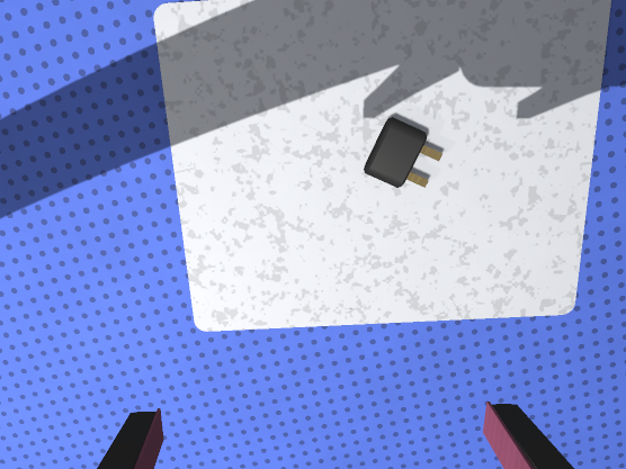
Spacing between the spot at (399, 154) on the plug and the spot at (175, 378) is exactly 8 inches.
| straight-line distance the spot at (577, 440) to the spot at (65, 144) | 15 inches. |
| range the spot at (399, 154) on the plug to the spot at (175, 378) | 8 inches. |
